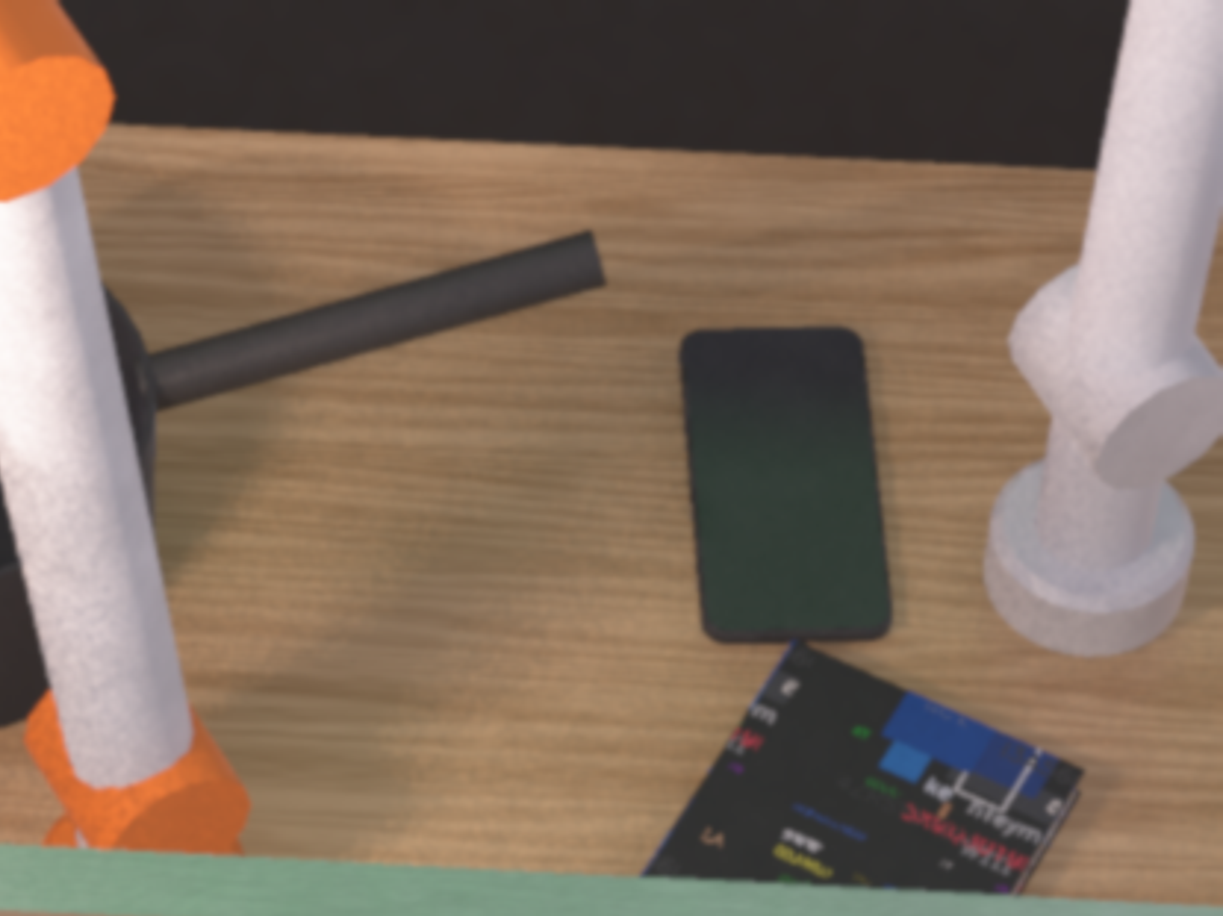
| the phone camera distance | 2.17 m |
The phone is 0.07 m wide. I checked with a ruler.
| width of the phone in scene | 0.07 m |
